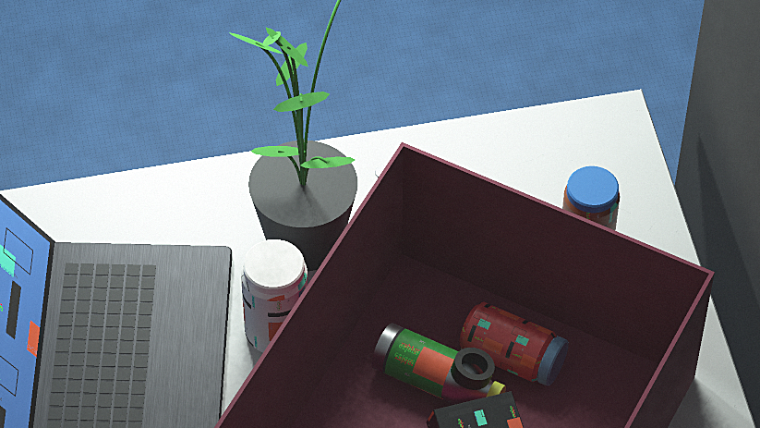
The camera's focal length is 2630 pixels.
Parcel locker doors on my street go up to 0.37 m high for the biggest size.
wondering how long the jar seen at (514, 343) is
approximately 0.13 m

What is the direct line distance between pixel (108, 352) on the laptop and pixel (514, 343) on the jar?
approximately 0.49 m

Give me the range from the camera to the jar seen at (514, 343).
approximately 3.12 m

